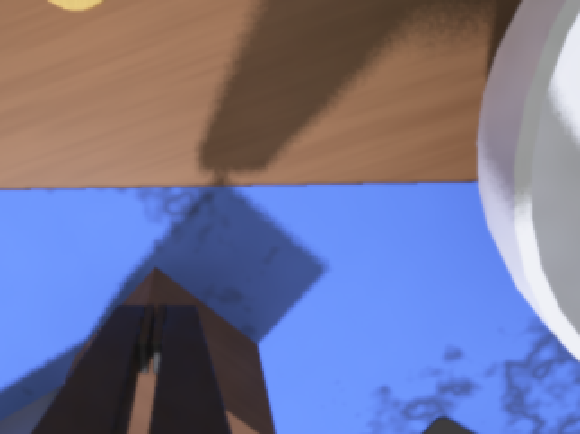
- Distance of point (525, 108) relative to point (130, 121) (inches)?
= 3.6
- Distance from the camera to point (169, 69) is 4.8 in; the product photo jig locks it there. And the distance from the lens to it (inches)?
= 4.8
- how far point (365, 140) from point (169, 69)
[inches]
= 2.3
